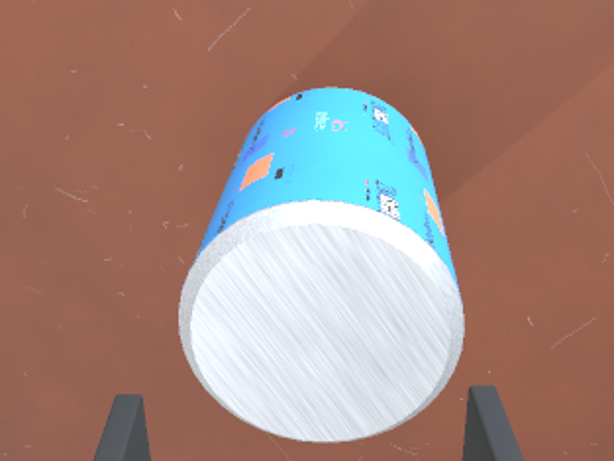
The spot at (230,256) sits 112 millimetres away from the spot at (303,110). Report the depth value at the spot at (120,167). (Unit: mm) 396 mm.
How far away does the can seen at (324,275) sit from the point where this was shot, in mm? 245 mm.
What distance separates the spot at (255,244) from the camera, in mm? 241 mm.
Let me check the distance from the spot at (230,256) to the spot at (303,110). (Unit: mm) 112 mm.
